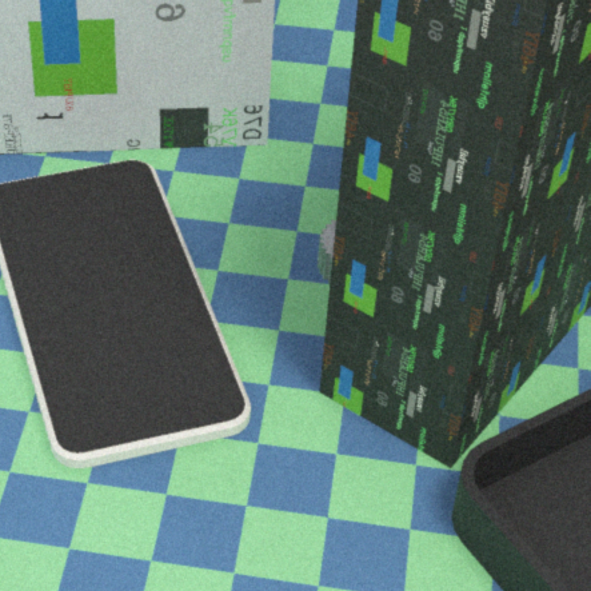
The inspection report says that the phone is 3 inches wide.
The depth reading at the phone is 23.8 inches.
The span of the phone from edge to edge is 3 inches.
